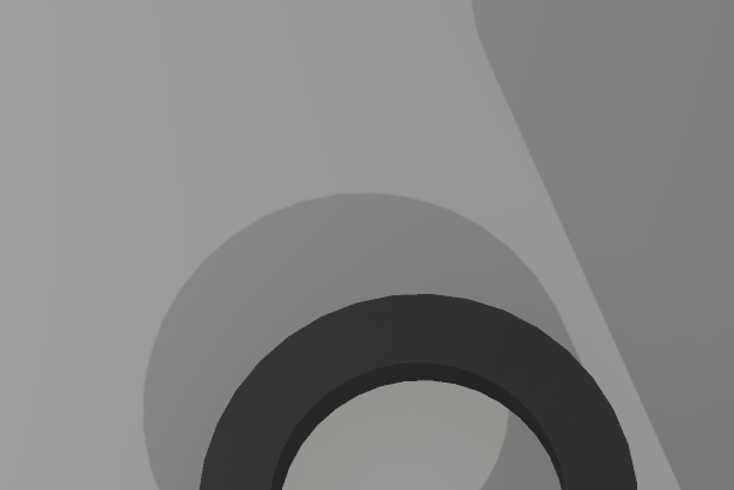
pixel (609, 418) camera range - 64.7 cm
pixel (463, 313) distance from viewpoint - 65.6 cm
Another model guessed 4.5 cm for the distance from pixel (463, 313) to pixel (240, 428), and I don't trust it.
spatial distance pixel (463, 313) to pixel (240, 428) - 6.4 cm
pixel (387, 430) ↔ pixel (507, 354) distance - 4.3 cm
